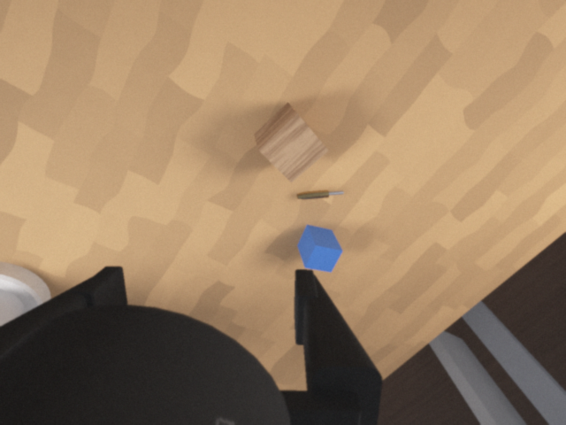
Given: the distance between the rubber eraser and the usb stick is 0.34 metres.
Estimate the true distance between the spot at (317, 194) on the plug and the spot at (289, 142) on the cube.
The distance is about 0.09 metres.
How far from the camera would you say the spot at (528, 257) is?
The spot at (528, 257) sits about 0.466 metres away.
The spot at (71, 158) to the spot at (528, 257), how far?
That's roughly 0.604 metres.
